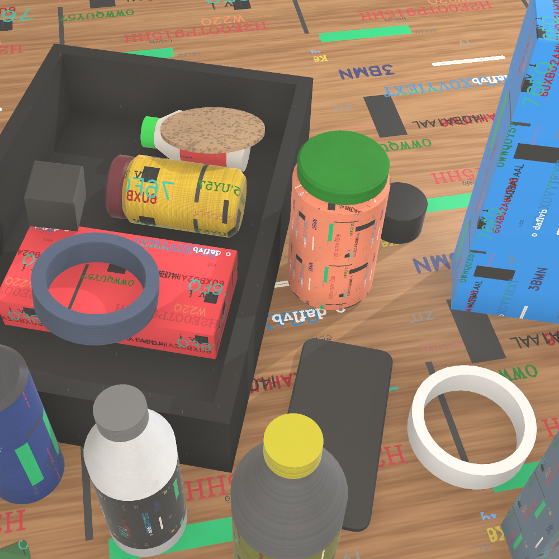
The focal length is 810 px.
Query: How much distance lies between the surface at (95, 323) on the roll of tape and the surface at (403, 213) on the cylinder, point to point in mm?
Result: Approximately 296 mm
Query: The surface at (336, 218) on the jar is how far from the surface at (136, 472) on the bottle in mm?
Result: Approximately 241 mm
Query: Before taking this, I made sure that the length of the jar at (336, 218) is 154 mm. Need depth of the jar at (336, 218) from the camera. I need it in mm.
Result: Approximately 605 mm
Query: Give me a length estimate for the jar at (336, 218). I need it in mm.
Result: 154 mm
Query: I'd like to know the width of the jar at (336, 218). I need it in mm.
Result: Approximately 73 mm
